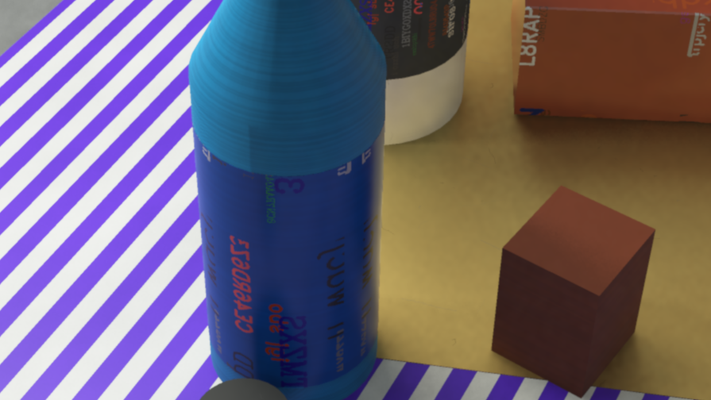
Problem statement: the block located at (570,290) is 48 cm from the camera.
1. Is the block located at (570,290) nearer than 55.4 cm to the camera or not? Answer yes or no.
Yes.
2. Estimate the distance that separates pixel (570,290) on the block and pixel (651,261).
About 8.5 cm.
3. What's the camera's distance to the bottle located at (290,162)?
About 42.6 cm.
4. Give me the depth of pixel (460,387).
About 51.1 cm.
